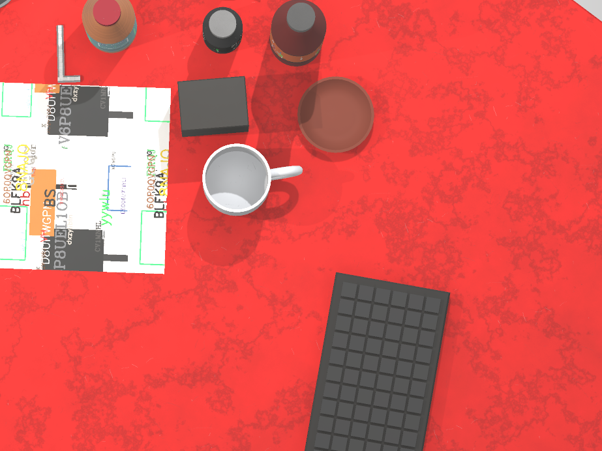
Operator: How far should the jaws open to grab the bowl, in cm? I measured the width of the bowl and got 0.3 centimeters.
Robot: I think there's been a mix-up: it looks like 9 centimeters, not 0.3 centimeters.
